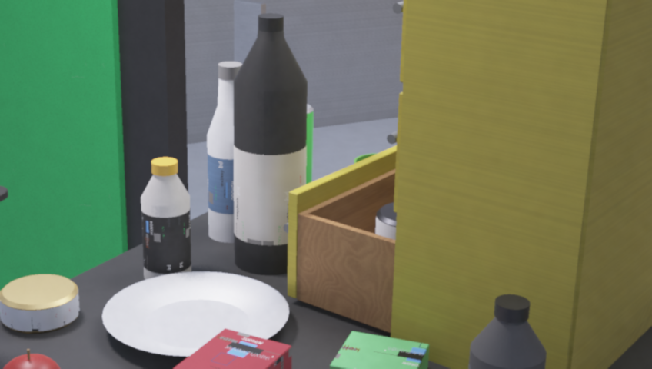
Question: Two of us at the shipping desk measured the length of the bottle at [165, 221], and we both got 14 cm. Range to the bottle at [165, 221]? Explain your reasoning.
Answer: Physical size = 14.0 cm, as given
Edge pixels: (163, 157), (168, 273)
Size in the image = sqrt((168 - 163)^2 + (273 - 157)^2) = 116 px
Focal length: about 1110 px
Depth = focal length * physical size / size in the image = 1110 * 14.0 / 116 = 134.0 cm
